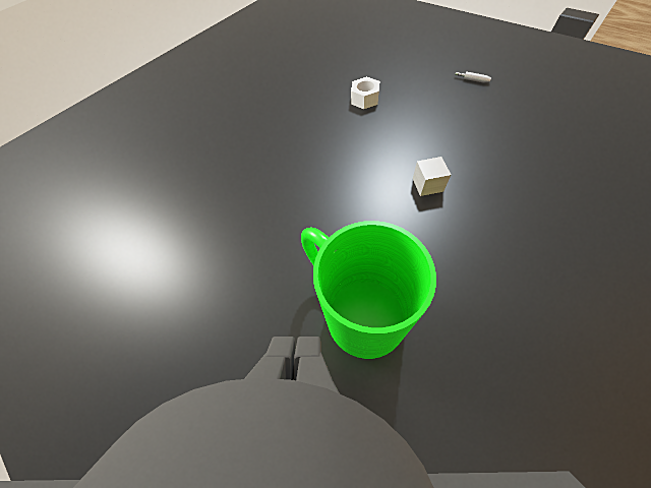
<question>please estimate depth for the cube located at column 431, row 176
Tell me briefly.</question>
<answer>About 11.7 in from the camera.</answer>
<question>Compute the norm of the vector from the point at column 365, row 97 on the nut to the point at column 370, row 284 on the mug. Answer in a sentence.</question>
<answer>They're about 10.6 in apart.</answer>
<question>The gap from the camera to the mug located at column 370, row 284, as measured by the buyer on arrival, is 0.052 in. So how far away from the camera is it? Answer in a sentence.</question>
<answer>Roughly 10.6 in. The 0.052 in figure must have the wrong number or unit.</answer>
